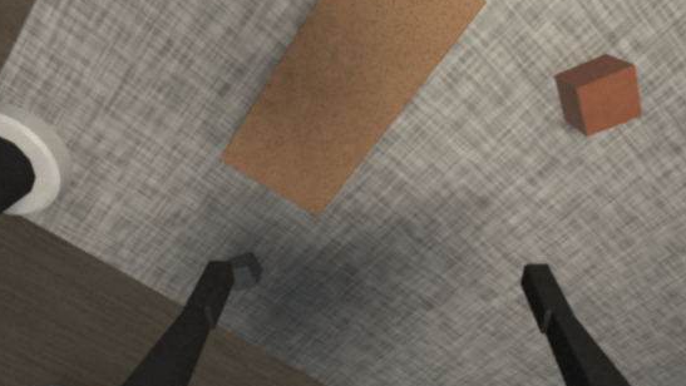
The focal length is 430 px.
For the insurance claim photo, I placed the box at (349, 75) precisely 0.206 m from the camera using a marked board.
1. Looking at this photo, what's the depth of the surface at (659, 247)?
That's 0.329 m.
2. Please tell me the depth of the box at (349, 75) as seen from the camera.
0.206 m from the camera.
